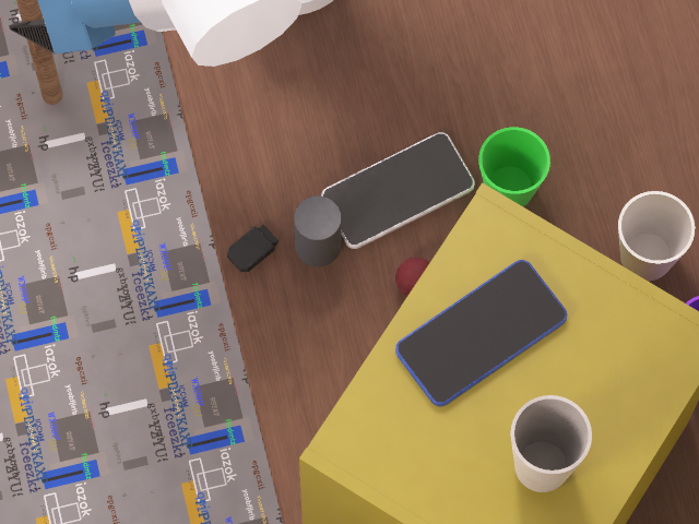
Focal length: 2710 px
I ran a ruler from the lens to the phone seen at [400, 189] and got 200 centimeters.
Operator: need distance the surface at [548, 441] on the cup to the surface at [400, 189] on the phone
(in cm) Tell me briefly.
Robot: Straight line: 34 centimeters.
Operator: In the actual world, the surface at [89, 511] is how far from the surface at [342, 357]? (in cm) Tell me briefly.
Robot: 75 centimeters
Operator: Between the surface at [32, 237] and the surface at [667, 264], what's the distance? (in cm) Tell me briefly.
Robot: Straight line: 97 centimeters.
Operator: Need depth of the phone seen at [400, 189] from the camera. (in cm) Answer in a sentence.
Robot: The depth is 200 centimeters.
